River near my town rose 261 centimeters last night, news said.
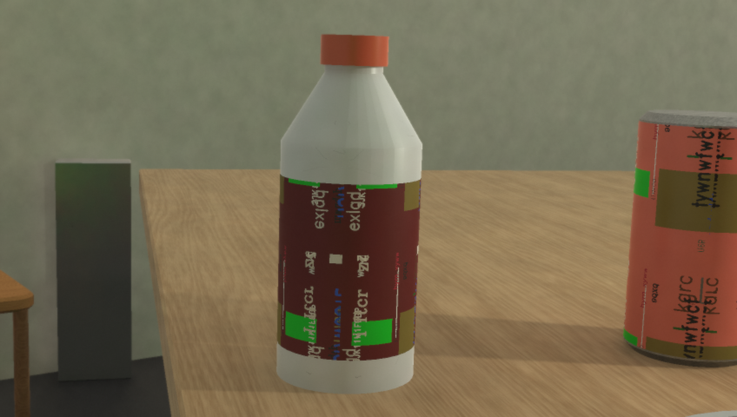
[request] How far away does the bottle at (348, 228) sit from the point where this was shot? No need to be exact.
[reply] ~43 centimeters.
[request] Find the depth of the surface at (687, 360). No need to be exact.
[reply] ~49 centimeters.
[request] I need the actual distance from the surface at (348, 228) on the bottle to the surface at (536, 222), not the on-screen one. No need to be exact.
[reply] ~51 centimeters.
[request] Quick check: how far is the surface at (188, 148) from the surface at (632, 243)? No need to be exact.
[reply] ~262 centimeters.
